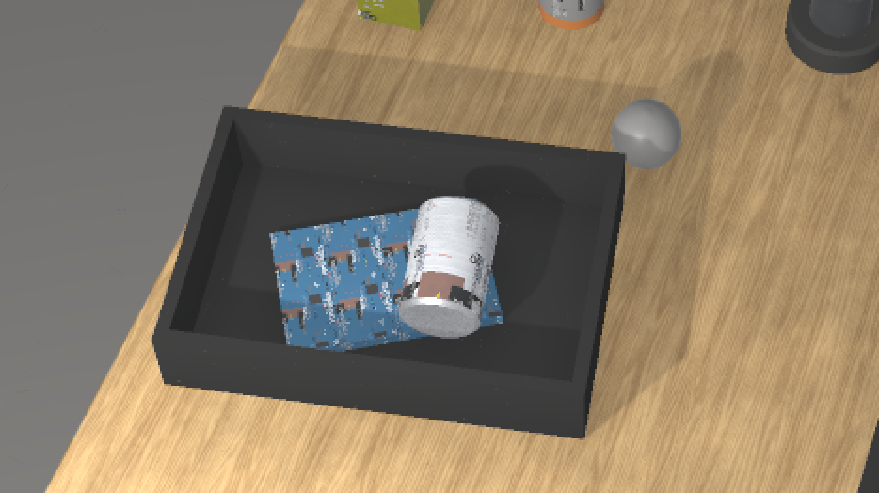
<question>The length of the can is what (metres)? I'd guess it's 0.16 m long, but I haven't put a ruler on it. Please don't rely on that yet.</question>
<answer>0.13 m</answer>
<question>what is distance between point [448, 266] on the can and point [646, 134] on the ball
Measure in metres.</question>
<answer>0.24 m</answer>
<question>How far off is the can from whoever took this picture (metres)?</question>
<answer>1.96 m</answer>
